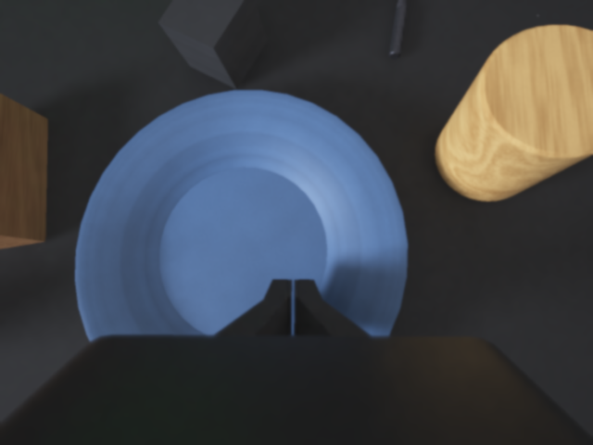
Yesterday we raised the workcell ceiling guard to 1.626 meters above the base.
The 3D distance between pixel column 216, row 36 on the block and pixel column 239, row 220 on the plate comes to 0.08 meters.
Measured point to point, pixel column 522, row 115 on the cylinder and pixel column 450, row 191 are 0.054 meters apart.
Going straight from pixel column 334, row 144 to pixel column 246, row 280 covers 0.071 meters.
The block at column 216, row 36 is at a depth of 0.141 meters.
